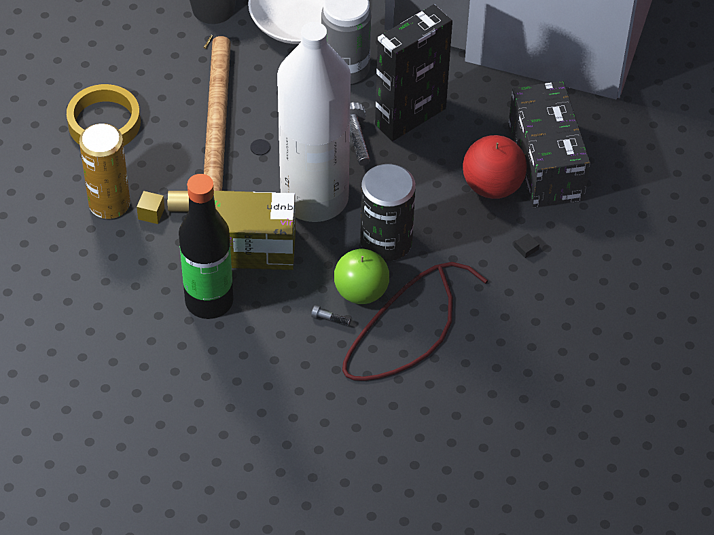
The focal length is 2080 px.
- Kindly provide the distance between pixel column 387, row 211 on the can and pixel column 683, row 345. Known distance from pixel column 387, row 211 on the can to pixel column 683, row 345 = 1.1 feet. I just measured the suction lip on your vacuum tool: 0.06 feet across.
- 1.1 feet.
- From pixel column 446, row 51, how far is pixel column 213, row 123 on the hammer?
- Around 0.9 feet.
